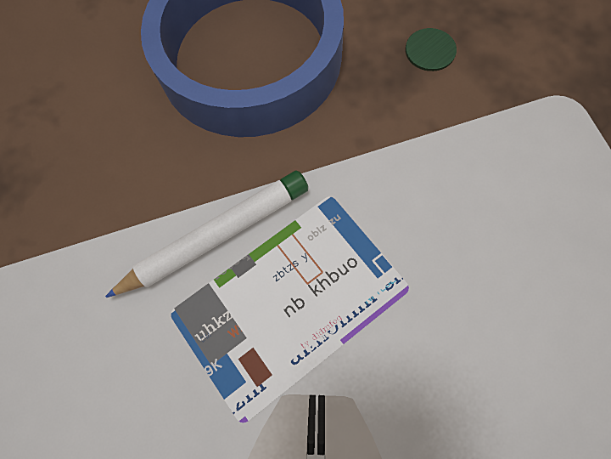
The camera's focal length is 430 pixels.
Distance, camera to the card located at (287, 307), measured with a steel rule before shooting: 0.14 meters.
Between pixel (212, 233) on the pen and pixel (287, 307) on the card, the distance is 0.034 meters.
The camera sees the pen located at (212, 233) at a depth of 0.141 meters.
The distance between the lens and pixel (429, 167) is 0.155 meters.
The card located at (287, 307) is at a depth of 0.14 meters.
